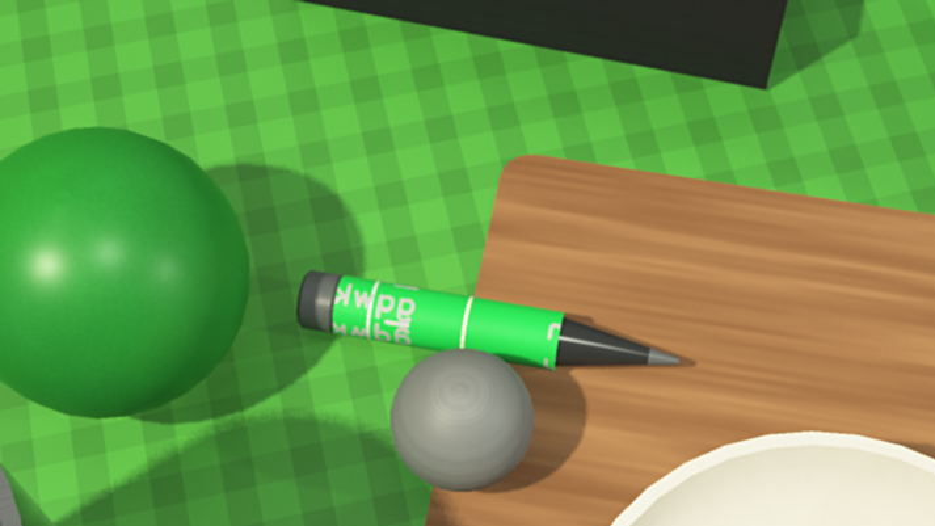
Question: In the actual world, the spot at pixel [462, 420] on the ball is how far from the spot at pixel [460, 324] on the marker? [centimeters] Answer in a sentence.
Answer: It comes to 3.7 cm.

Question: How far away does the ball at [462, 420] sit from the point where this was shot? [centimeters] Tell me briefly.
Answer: About 33.8 cm.

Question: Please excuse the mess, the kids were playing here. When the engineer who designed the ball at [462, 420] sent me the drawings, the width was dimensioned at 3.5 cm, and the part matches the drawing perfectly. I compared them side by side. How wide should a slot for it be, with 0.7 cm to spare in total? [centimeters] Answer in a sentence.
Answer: That would be 4.2 cm.

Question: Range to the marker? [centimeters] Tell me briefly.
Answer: 40.1 cm.

